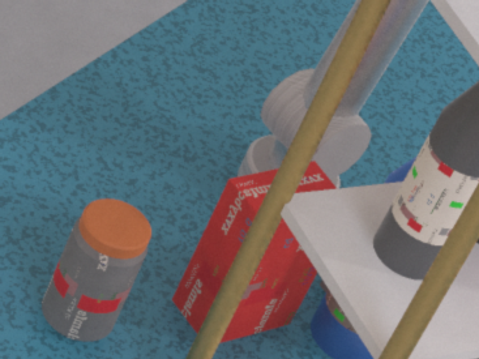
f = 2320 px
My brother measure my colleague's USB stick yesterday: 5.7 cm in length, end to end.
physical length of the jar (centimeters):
13
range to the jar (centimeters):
198
